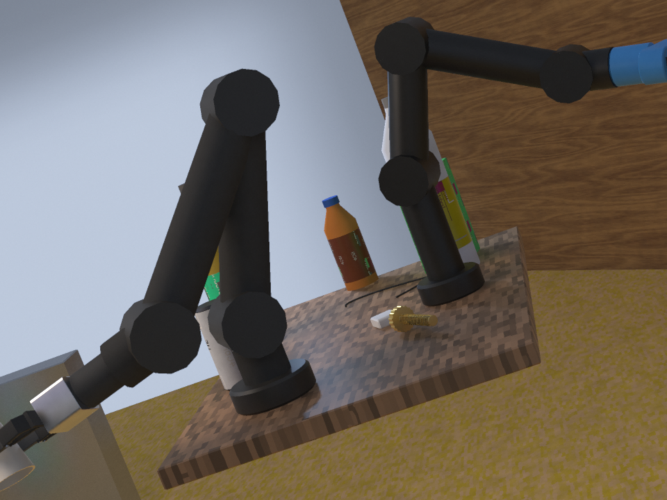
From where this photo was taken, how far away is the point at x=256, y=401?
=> Around 1.86m.
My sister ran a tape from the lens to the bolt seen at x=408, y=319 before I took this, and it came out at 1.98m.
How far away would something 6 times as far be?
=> 11.88m.
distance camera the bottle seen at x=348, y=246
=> Around 2.48m.
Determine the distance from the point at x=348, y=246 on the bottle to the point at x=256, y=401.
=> Around 0.67m.
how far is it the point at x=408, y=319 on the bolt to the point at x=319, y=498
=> Around 2.67m.
